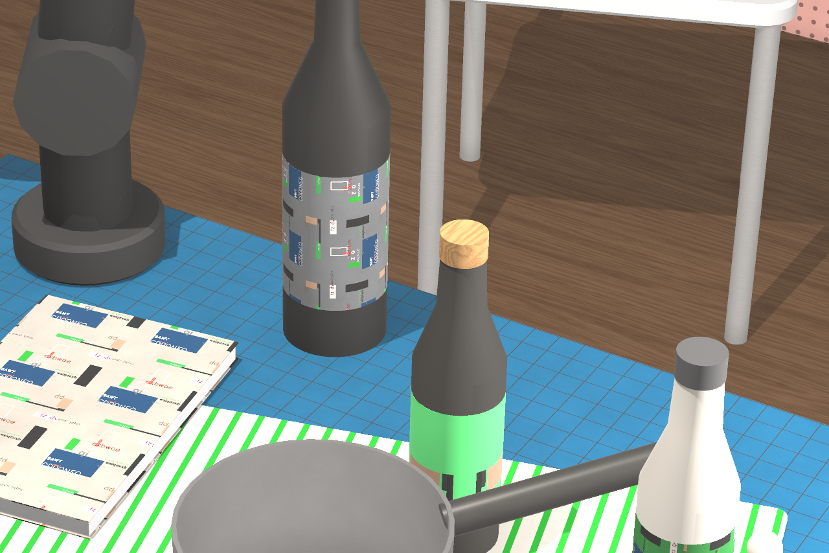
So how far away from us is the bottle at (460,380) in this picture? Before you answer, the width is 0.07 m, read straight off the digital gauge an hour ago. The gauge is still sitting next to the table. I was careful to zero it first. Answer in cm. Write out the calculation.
Physical size: about 7.0 cm (from the question)
Edge pixels: (412, 358), (506, 362)
Size in the image = sqrt((506 - 412)^2 + (362 - 358)^2) = 94 px
Focal length: about 2630 px
Distance = focal length * physical size / size in the image = 2630 * 7.0 / 94 = 195.9 cm
